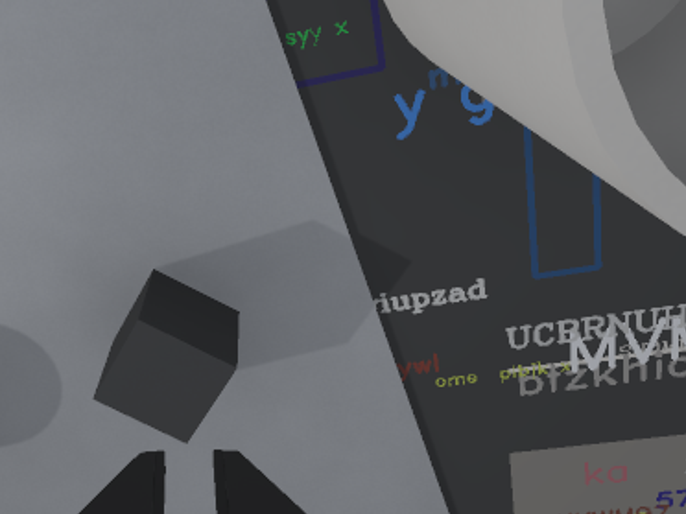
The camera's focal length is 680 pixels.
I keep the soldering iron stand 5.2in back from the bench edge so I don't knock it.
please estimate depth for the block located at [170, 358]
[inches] Approximately 5.7in
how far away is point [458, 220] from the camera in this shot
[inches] Approximately 6.5in
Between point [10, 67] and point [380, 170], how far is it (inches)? Approximately 3.4in
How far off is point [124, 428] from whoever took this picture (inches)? Approximately 7.1in
